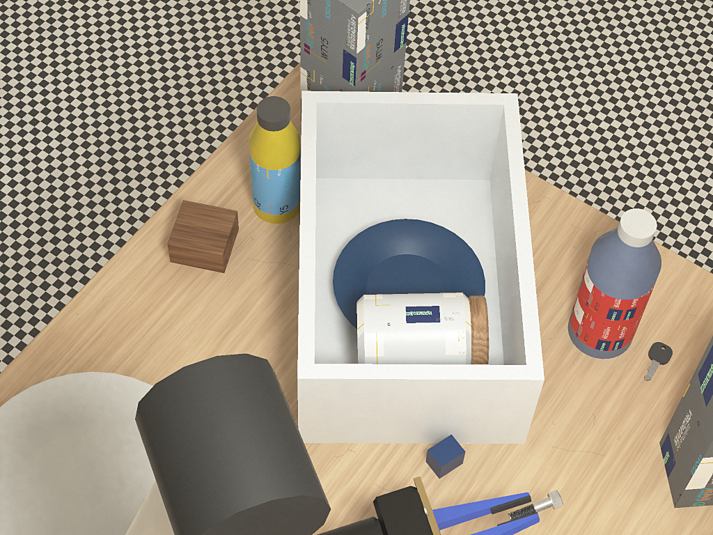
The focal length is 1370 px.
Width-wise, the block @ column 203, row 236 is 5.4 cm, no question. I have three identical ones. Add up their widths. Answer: 16.2 cm
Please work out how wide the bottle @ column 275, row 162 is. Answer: 4.2 cm
